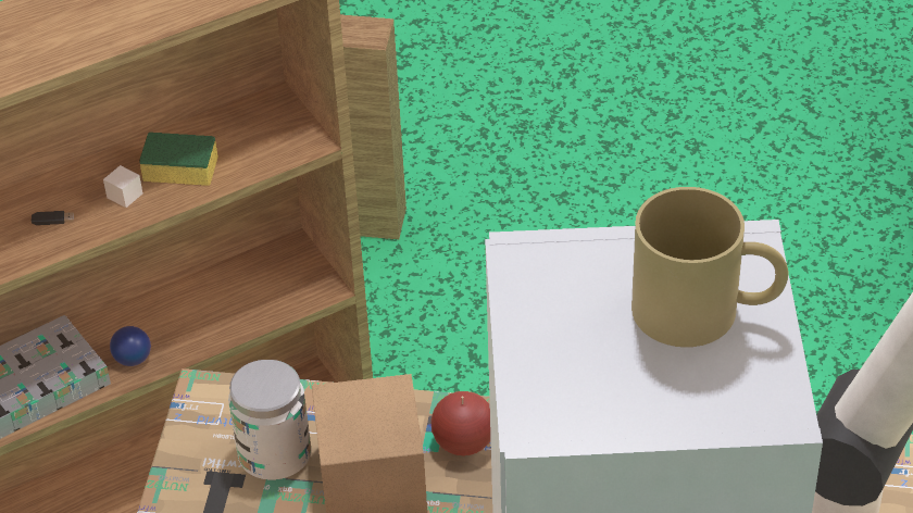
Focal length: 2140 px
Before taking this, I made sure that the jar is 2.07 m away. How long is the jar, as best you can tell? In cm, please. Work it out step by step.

Distance from the camera ~ 207.0 cm, as given
Opposite edges: (261, 360), (278, 478)
Span in the image = sqrt((278 - 261)**2 + (478 - 360)**2) = 119 px
Actual span = distance from the camera * span in the image / focal length = 207.0 * 119 / 2140 = 11.5 cm
